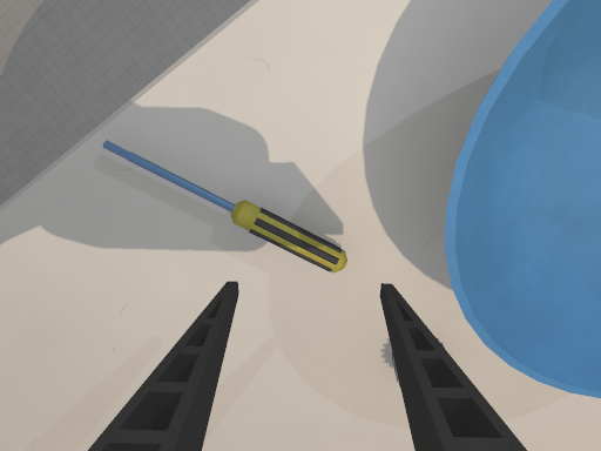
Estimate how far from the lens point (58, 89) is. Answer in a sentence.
In camera coordinates, point (58, 89) has a depth of 1048 millimetres.
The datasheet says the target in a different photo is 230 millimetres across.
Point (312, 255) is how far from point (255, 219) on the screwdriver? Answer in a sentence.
The straight-line distance between point (255, 219) on the screwdriver and point (312, 255) is 29 millimetres.
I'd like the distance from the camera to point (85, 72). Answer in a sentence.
Point (85, 72) sits 1024 millimetres from the camera.
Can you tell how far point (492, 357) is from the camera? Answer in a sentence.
The camera depth at point (492, 357) is 193 millimetres.
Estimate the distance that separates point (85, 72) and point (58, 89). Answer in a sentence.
A straight line from point (85, 72) to point (58, 89) would be 102 millimetres long.
